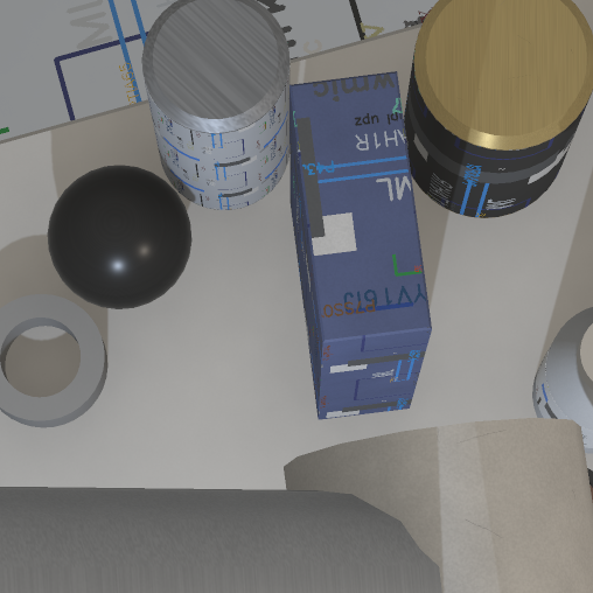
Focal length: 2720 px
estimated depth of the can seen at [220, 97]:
0.972 m
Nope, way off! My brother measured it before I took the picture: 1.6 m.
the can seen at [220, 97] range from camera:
1.6 m
